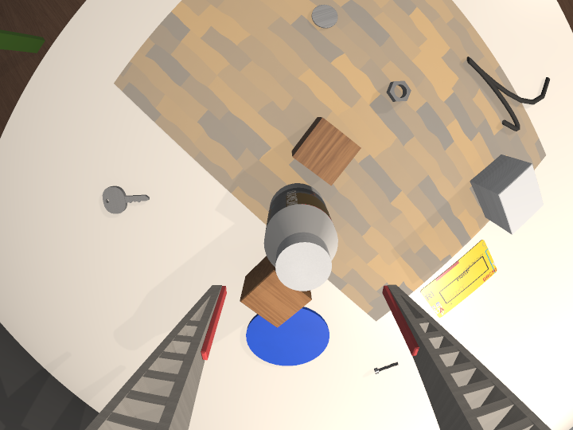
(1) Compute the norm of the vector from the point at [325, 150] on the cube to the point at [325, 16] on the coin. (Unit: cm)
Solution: 10.9
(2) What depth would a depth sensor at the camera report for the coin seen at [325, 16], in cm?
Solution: 18.9
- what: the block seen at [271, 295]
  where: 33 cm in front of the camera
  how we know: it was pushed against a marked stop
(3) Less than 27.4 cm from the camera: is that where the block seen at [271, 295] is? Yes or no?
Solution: No.
